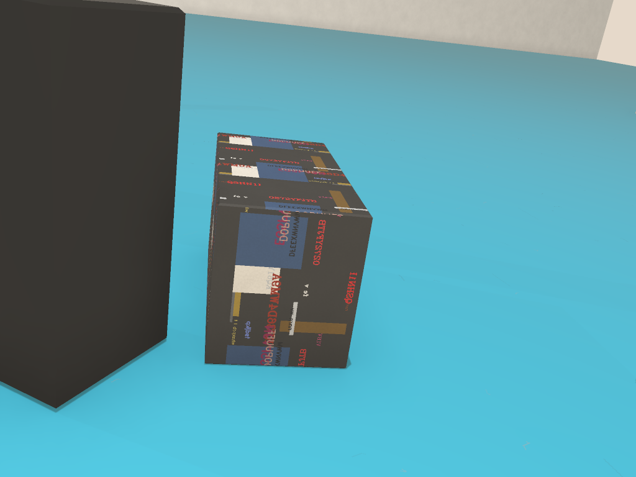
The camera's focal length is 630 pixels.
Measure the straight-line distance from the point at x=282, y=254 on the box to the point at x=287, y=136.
49.9cm
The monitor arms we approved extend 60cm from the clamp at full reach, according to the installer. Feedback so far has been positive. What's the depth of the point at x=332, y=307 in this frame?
28.1cm
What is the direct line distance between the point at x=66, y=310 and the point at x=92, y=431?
4.6cm
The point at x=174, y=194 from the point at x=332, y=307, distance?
8.5cm
